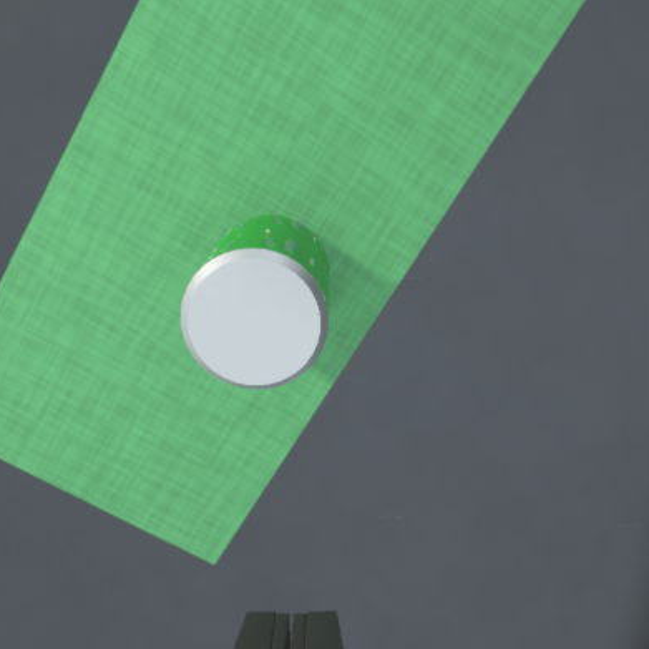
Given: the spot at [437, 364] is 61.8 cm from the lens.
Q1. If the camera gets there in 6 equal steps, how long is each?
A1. That comes to 10.3 cm.

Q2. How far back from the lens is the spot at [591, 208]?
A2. The camera is 57.7 cm from the spot at [591, 208].

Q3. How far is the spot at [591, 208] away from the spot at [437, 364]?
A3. Straight line: 17.4 cm.

